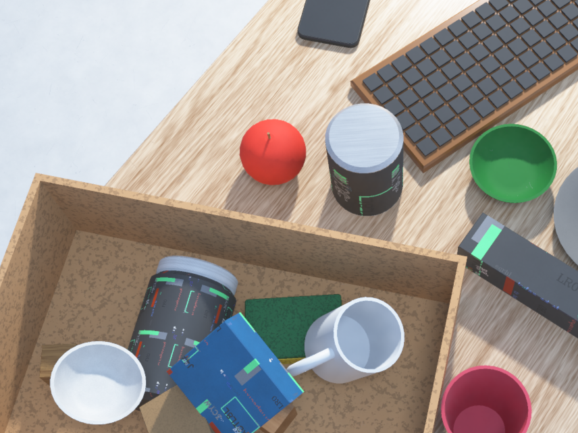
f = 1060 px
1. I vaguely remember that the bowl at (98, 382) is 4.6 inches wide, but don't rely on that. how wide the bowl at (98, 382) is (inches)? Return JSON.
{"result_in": 3.1}
